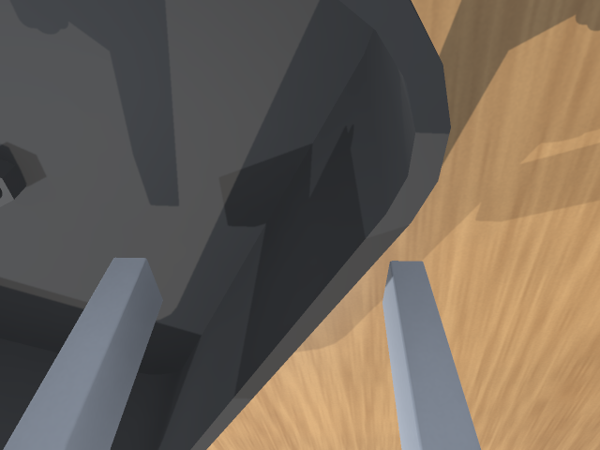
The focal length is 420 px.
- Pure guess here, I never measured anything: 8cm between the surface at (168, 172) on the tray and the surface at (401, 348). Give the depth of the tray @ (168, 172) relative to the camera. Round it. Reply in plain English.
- 9cm.
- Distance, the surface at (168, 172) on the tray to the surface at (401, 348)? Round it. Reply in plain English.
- It comes to 6cm.
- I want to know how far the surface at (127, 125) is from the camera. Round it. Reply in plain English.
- The depth is 8cm.
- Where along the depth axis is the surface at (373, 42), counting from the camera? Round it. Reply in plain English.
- Around 7cm.
